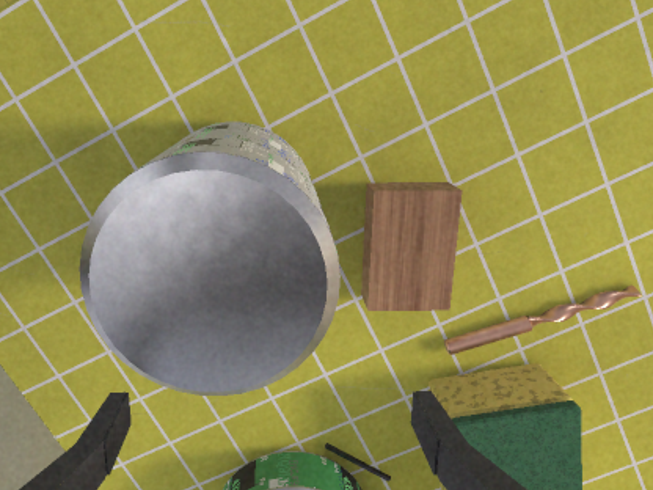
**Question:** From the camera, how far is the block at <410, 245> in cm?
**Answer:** around 24.2 centimetres

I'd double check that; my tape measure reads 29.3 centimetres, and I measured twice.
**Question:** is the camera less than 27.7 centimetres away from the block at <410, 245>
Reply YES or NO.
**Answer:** NO

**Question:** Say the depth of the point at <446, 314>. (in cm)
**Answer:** around 33.4 centimetres

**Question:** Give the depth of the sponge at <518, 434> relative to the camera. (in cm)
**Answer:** around 30.6 centimetres

